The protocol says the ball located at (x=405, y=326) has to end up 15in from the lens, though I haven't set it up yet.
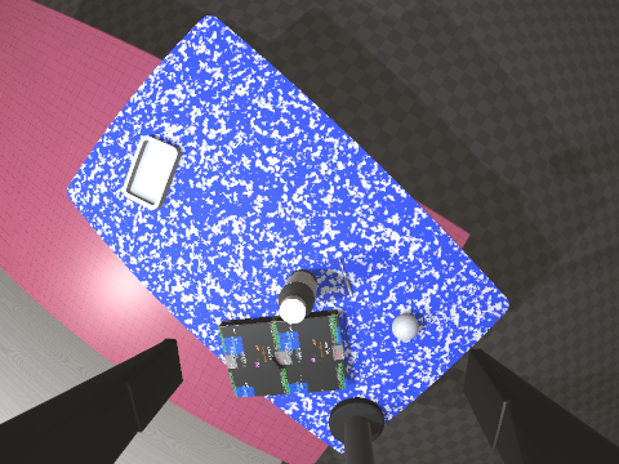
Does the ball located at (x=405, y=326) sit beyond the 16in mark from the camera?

yes

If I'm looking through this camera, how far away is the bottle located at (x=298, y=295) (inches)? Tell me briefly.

Roughly 17in from the viewpoint.

